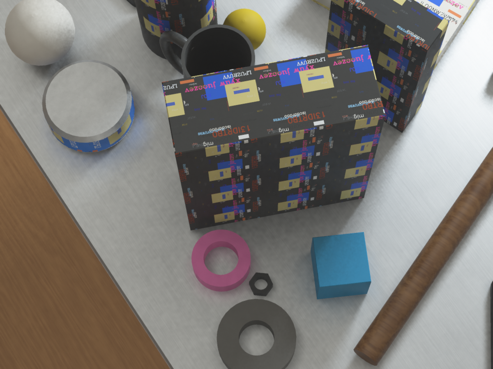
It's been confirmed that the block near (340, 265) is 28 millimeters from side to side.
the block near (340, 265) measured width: 28 millimeters
